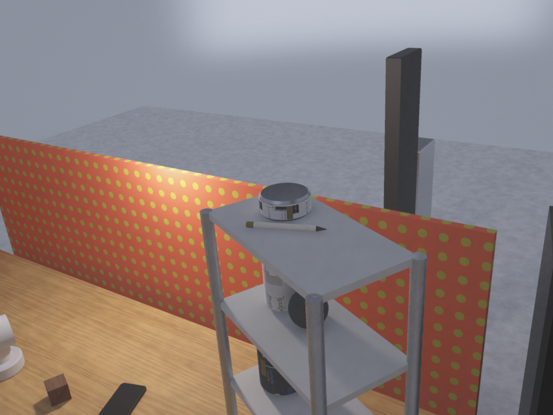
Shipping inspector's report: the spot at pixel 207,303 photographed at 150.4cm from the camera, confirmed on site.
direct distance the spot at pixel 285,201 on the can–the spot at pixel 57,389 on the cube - 75.5cm
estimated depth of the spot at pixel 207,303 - 150.4cm
